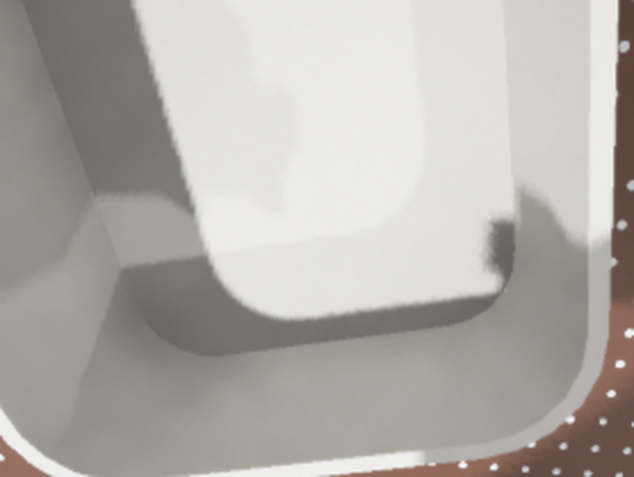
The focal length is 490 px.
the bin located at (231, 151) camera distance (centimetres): 20.8
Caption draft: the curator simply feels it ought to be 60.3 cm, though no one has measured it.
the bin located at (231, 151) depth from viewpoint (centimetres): 20.8
